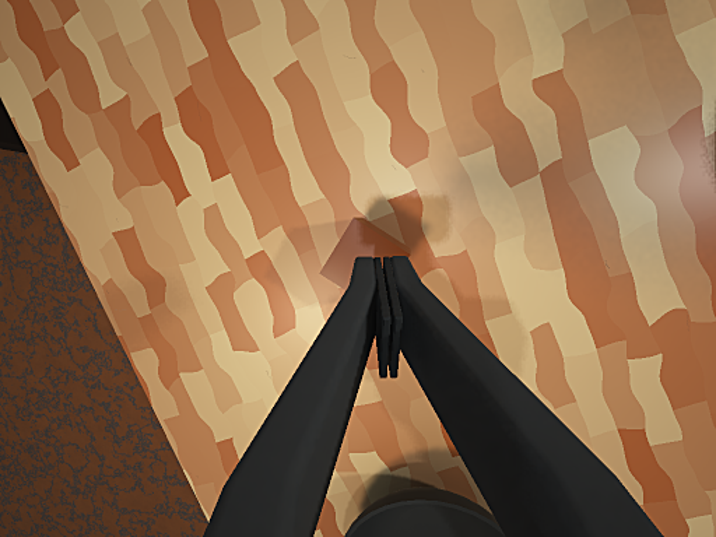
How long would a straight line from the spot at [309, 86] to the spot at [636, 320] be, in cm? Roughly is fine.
27

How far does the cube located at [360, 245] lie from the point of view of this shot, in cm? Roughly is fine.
19

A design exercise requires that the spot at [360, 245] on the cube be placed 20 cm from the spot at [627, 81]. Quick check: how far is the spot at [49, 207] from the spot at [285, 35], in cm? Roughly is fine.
141

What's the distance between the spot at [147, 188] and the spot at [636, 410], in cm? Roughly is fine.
40

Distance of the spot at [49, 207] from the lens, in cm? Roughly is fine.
114

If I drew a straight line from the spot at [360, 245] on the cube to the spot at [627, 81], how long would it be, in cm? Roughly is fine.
19

